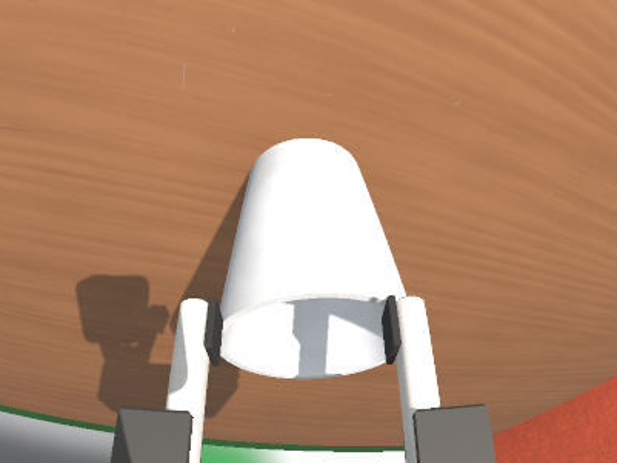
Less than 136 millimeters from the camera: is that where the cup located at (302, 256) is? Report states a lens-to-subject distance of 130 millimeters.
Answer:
yep
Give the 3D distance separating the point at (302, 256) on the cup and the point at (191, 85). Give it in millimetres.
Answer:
72 millimeters
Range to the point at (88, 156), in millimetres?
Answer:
171 millimeters
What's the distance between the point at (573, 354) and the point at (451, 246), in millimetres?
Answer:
264 millimeters
